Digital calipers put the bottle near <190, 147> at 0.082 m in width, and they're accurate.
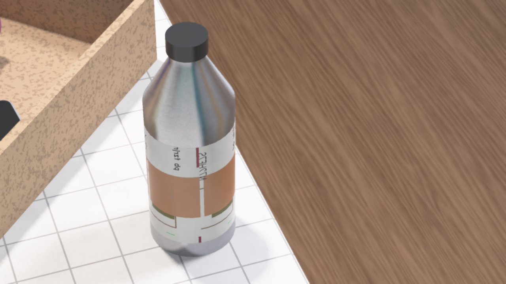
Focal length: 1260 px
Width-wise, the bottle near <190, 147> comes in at 0.082 m.
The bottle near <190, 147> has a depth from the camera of 1.119 m.
